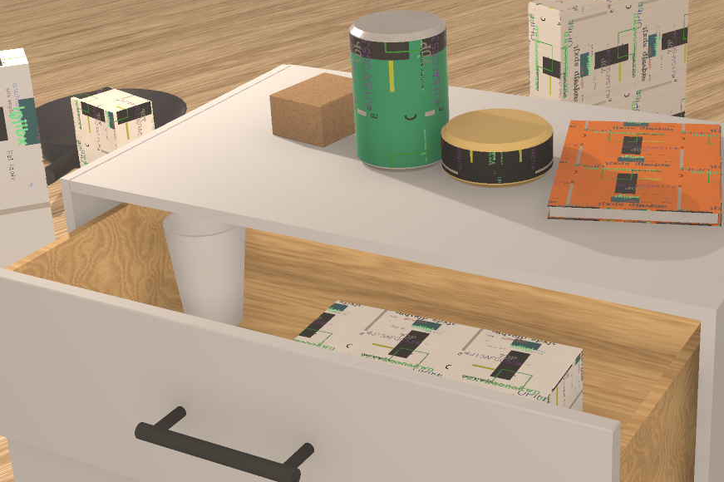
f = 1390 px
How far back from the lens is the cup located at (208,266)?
112 centimeters

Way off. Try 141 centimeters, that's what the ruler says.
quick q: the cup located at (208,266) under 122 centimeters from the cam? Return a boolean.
False

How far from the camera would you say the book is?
128 centimeters

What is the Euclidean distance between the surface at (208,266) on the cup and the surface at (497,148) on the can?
33 centimeters

